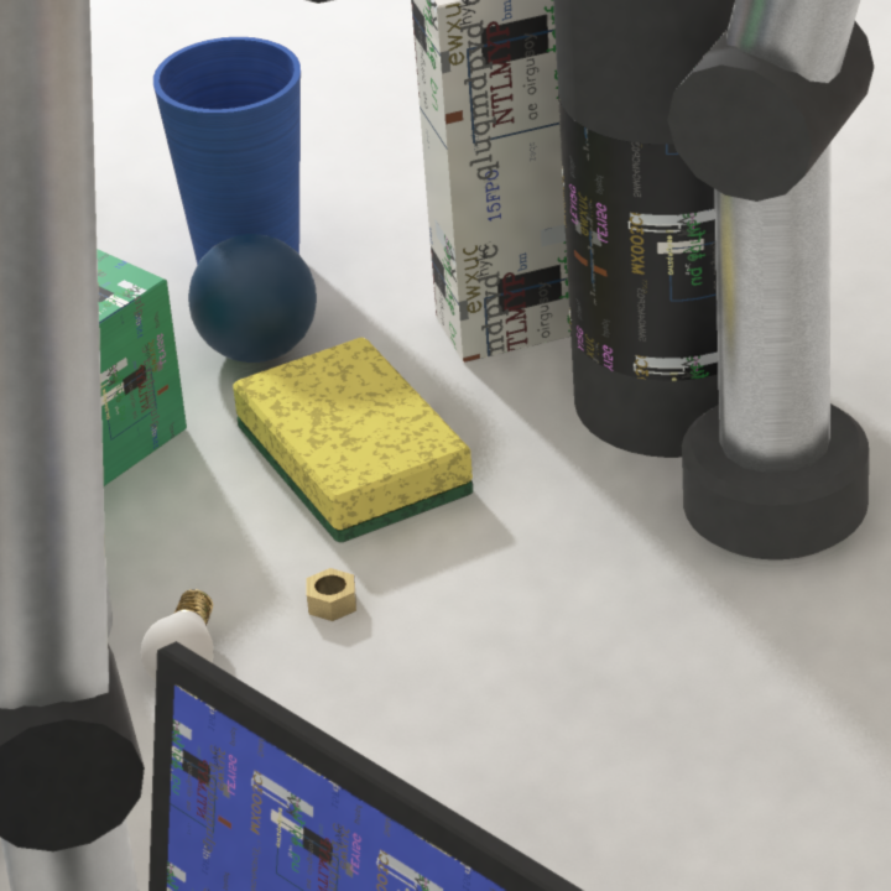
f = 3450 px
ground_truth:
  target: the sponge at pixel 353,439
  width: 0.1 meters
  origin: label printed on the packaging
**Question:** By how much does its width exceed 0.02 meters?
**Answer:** 0.08 meters.

